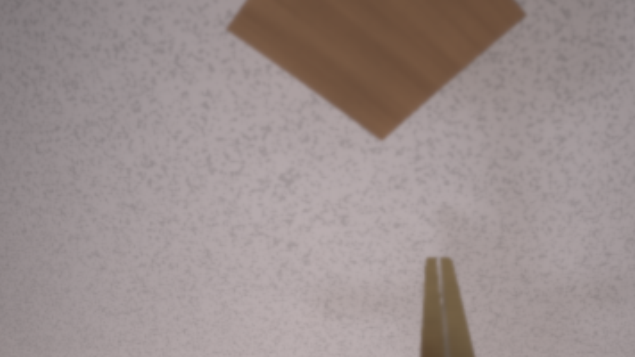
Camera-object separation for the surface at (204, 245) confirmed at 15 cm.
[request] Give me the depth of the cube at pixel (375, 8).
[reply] Depth: 6 cm.
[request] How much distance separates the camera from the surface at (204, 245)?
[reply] No need to estimate: it's 15 cm.
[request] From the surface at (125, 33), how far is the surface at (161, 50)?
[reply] Straight line: 1.1 cm.
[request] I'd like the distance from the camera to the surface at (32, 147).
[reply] It's 13.1 cm away.
